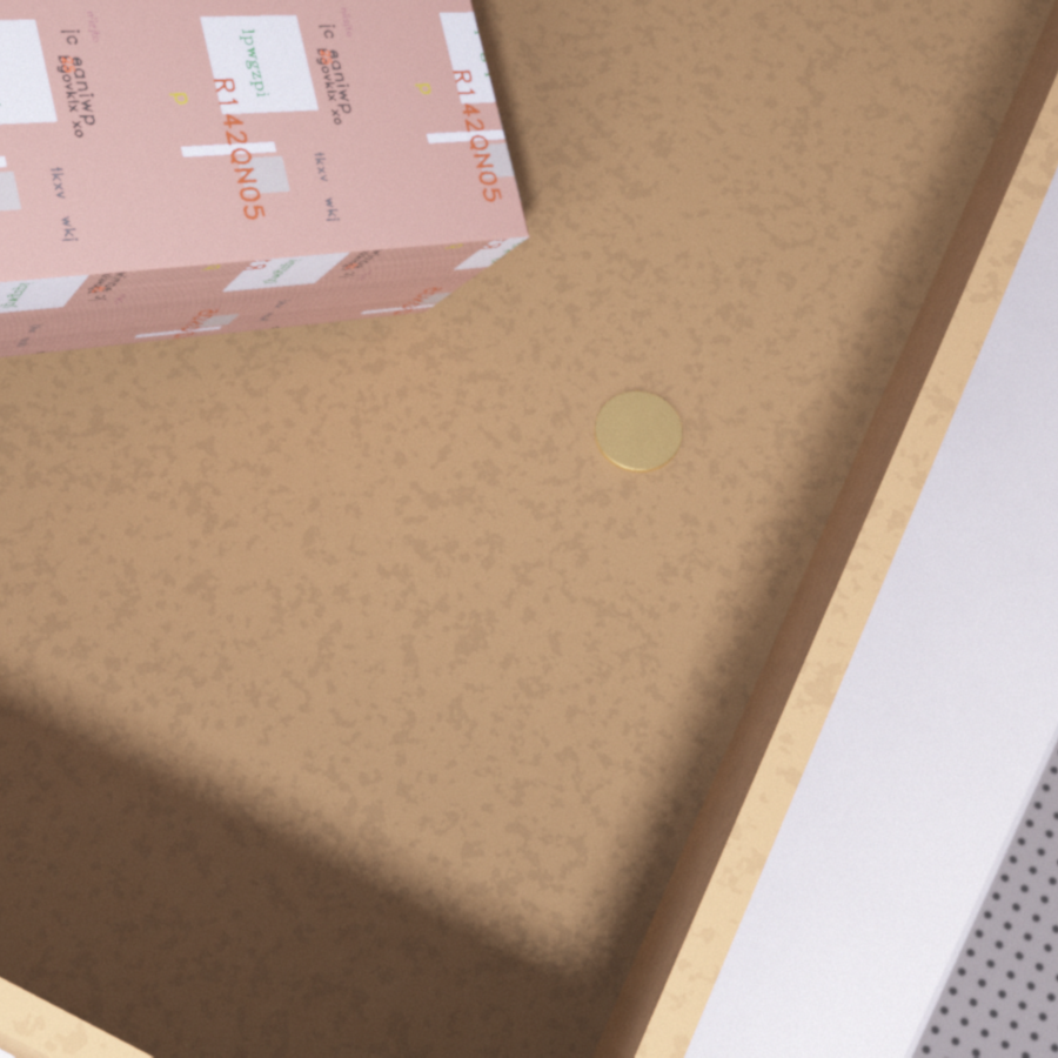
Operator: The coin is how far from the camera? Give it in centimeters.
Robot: 50.8
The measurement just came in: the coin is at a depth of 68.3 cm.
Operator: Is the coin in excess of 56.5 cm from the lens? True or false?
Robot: true
